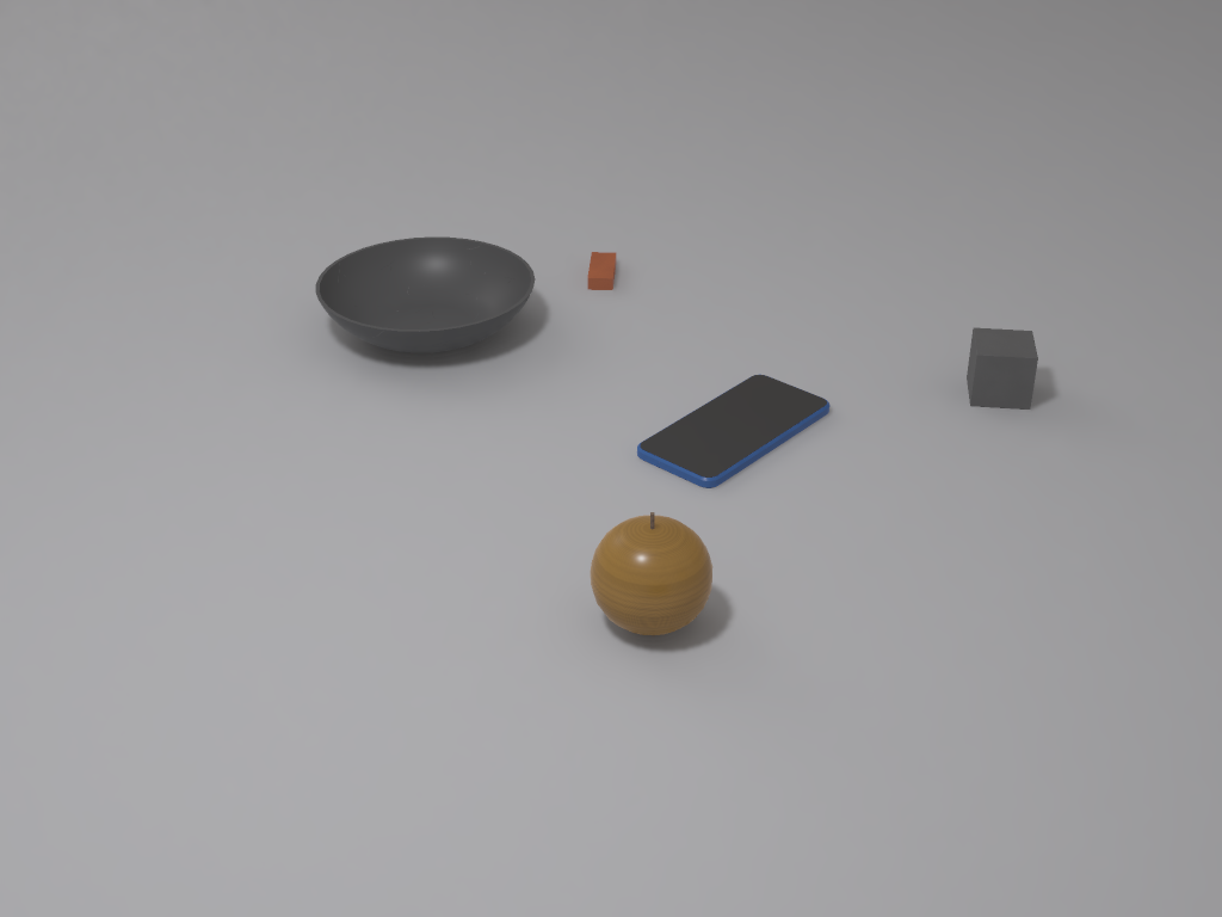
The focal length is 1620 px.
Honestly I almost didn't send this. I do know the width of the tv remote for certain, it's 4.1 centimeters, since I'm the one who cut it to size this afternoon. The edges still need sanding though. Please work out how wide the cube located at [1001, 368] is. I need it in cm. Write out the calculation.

Distance ≈ 114.6 cm
Edges: (968, 366), (1035, 370)
Span in the image = √((1035 − 968)² + (370 − 366)²) = 67 px
Actual span = distance × span in the image / focal length = 114.6 × 67 / 1620 = 4.7 cm
